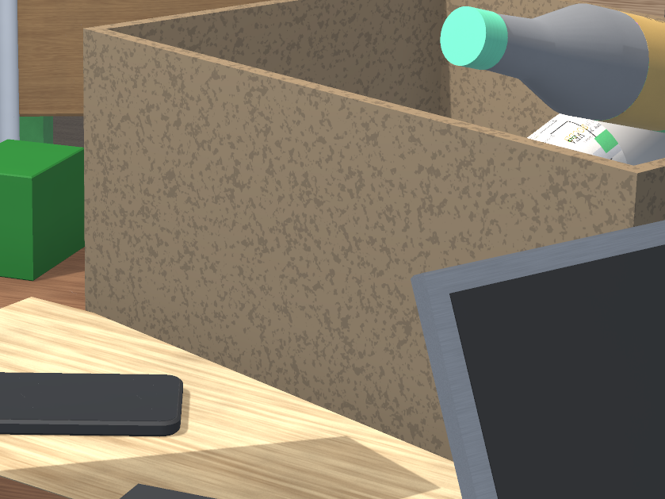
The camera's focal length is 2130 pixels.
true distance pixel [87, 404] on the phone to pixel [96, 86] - 210 millimeters
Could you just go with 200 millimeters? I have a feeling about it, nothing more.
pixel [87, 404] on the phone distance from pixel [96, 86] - 210 millimeters
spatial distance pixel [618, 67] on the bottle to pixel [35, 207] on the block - 387 millimeters
